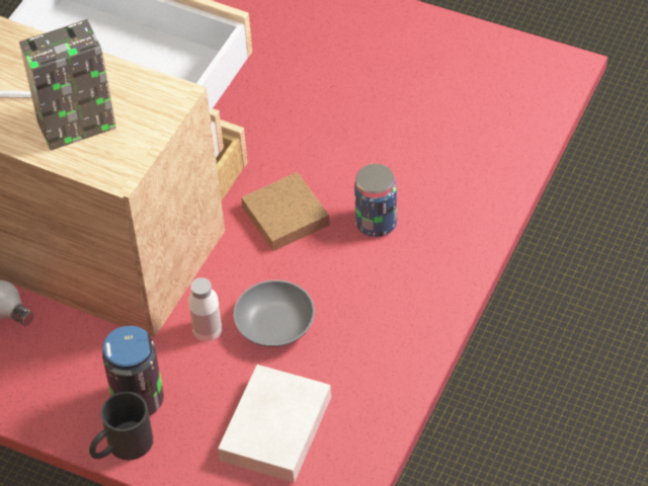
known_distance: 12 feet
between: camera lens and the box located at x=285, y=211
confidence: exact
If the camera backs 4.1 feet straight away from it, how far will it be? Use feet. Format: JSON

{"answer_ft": 16.1}

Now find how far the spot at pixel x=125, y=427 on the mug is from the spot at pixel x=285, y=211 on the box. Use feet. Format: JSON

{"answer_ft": 1.7}

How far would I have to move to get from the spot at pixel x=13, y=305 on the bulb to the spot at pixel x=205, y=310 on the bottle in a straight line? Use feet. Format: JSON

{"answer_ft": 1.1}

